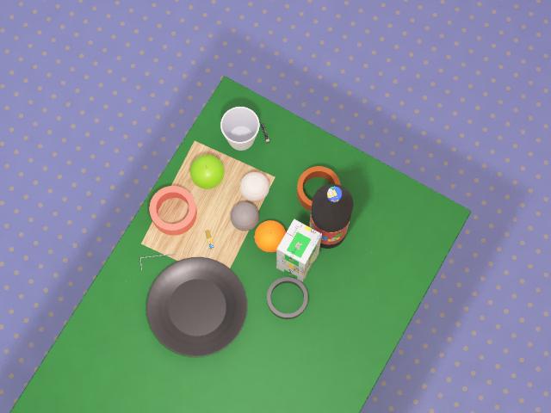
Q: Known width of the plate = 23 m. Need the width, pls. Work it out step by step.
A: 23 m can't be right, so I'll go by the picture.
Depth ≈ 255.0 cm
Opposite edges: (146, 307), (246, 307)
Apparent span = 246 - 146 = 100 px
Focal length ≈ 1120 px
True span = depth × apparent span / focal length = 255.0 × 100 / 1120 = 22.8 cm
